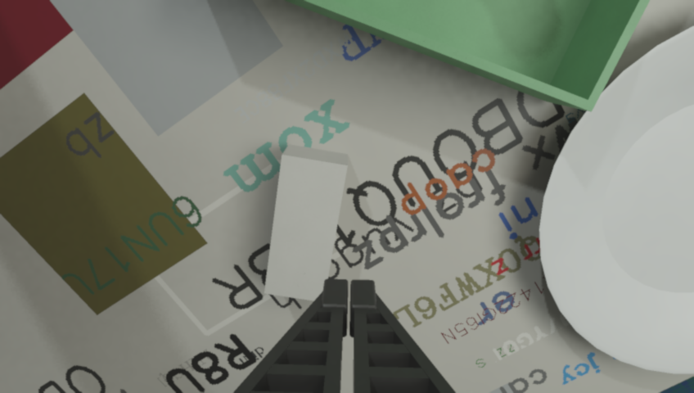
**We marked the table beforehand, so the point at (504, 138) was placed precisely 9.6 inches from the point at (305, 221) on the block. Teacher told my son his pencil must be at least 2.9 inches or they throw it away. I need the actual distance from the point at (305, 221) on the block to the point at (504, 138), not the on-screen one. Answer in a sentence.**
It comes to 9.6 inches.

